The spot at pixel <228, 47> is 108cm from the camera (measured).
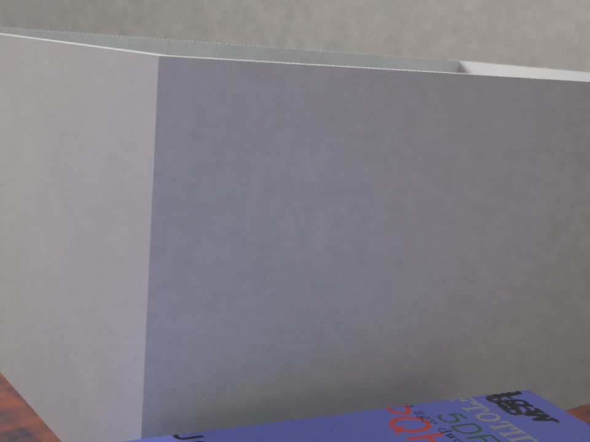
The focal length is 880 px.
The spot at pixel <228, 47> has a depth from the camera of 108cm.
